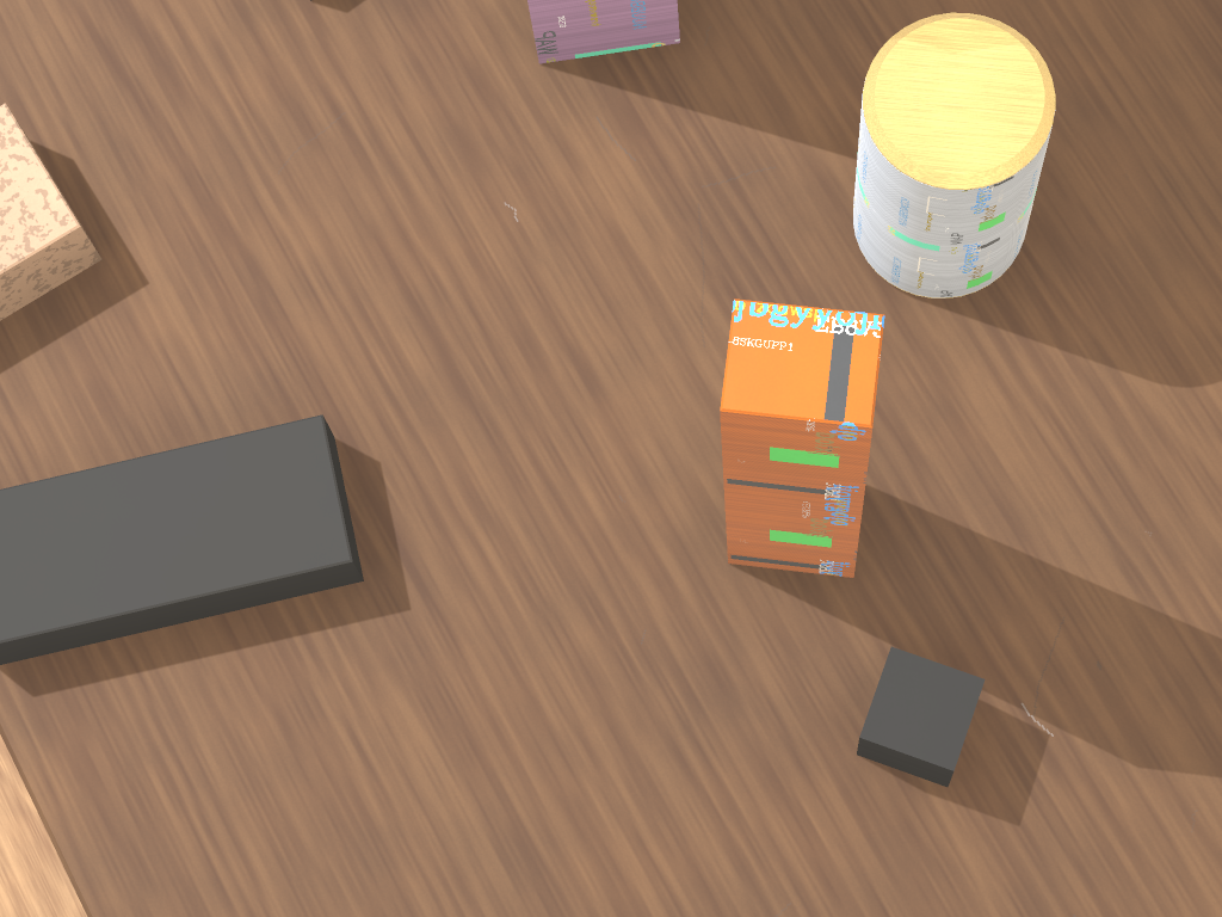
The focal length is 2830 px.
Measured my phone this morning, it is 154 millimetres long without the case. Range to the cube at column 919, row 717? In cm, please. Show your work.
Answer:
Actual span ≈ 3.4 cm
Opposite edges: (872, 700), (965, 733)
Span in the image = √((965 - 872)² + (733 - 700)²) = 99 px
Distance = focal length · actual span / span in the image = 2830 · 3.4 / 99 = 97.2 cm
